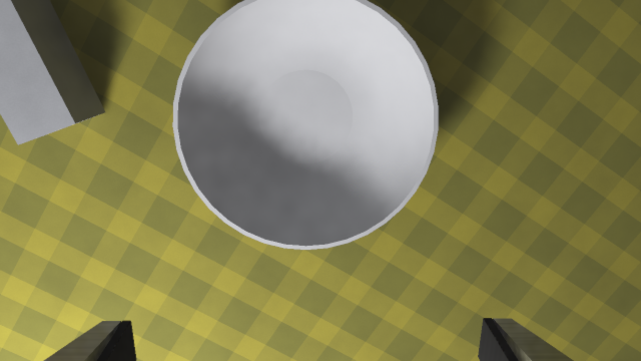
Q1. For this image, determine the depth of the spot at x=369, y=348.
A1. 16.2 inches

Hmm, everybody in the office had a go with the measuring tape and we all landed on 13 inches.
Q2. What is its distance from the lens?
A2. 13 inches

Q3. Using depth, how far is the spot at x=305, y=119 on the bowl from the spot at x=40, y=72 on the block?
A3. 5.5 inches

